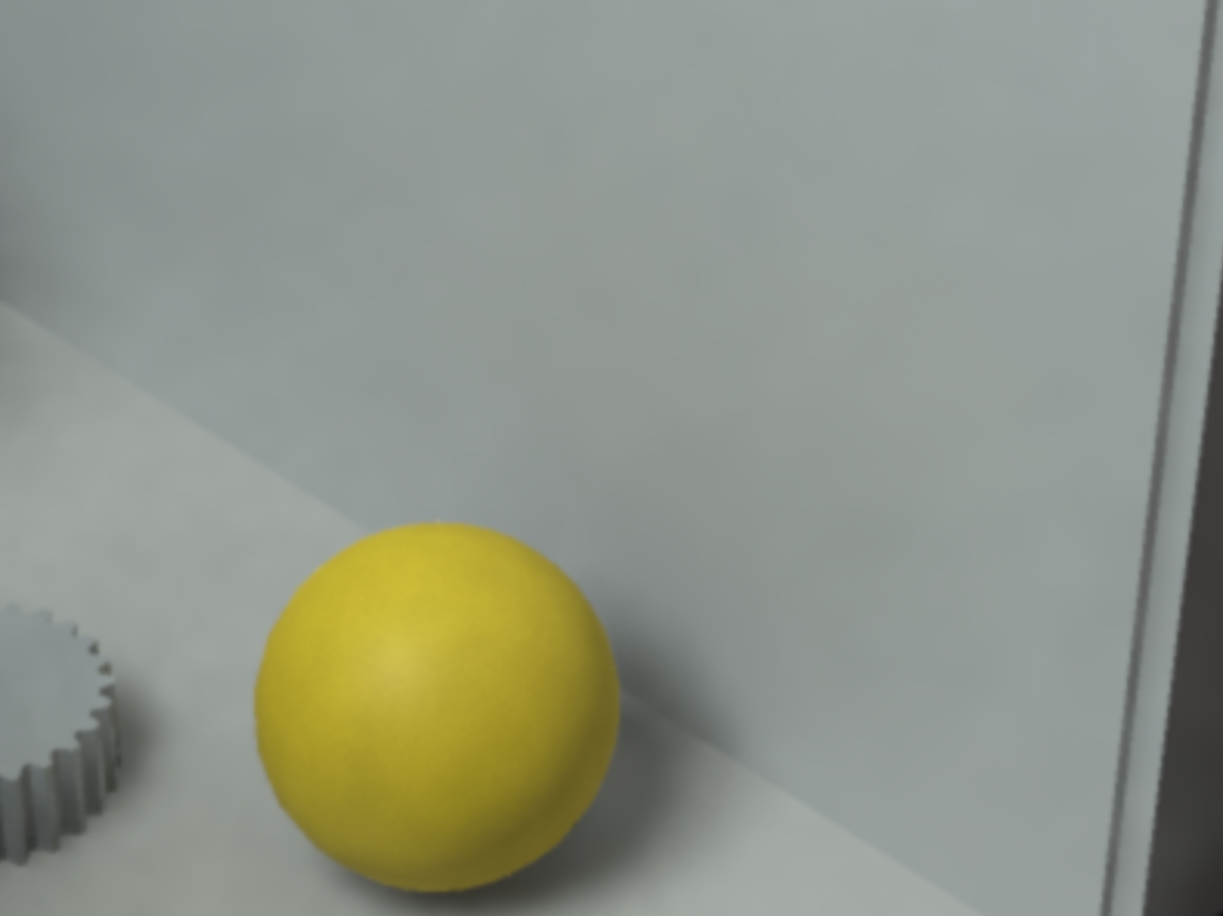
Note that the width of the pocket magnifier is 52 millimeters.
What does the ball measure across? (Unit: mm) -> 64 millimeters
